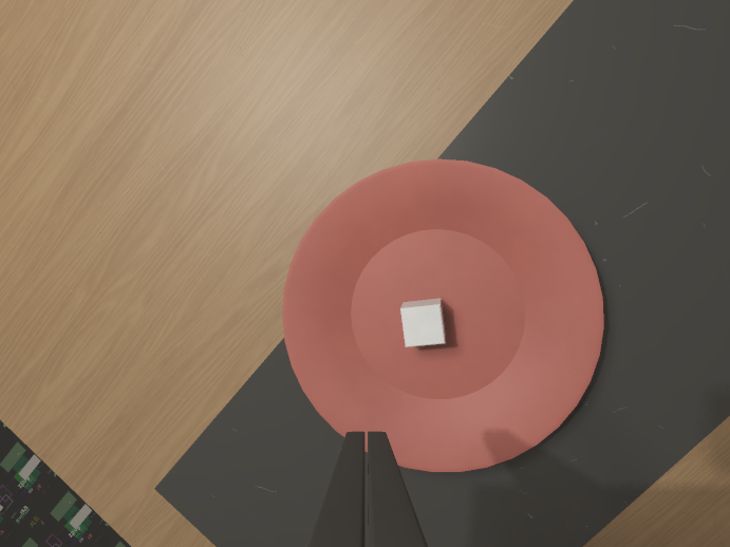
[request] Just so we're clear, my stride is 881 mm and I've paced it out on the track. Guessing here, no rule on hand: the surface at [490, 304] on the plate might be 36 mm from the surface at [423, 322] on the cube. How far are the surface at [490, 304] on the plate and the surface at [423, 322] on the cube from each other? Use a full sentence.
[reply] A straight line from the surface at [490, 304] on the plate to the surface at [423, 322] on the cube would be 48 mm long.
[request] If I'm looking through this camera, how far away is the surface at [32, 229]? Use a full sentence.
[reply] The camera is separated from the surface at [32, 229] by 375 mm.
